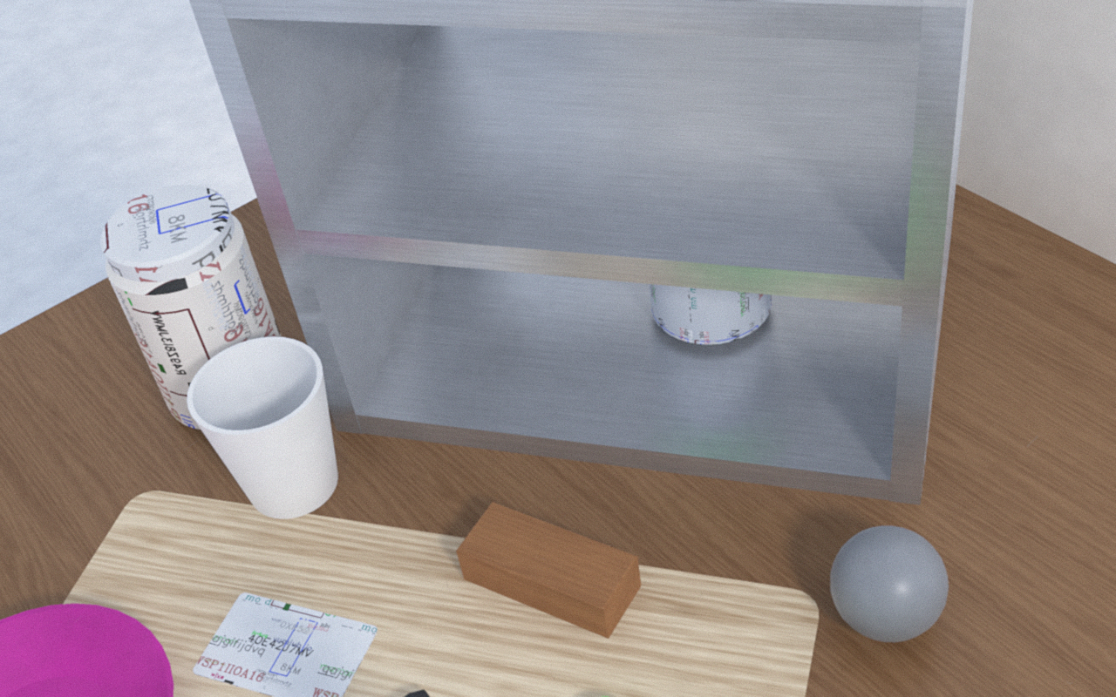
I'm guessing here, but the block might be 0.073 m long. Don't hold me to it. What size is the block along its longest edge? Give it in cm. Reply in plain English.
It's 9.4 cm long.
